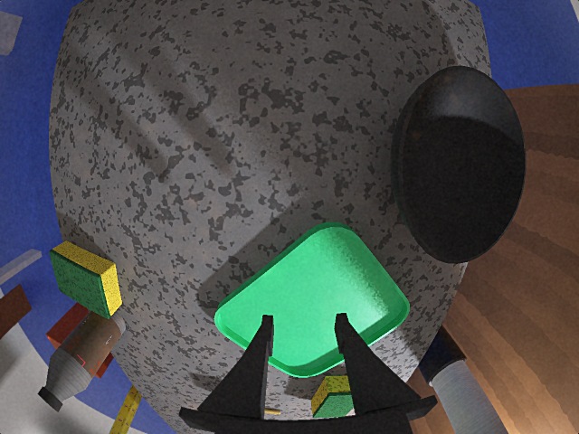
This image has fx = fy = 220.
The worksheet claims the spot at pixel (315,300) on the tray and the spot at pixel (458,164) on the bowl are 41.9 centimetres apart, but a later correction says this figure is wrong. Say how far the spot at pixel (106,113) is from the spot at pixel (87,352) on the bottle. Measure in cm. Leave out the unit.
26.4
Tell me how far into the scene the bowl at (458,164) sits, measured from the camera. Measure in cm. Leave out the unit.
17.6
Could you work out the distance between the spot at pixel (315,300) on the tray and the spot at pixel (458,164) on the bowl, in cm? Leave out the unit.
20.2
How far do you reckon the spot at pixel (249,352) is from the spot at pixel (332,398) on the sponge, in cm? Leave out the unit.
22.1
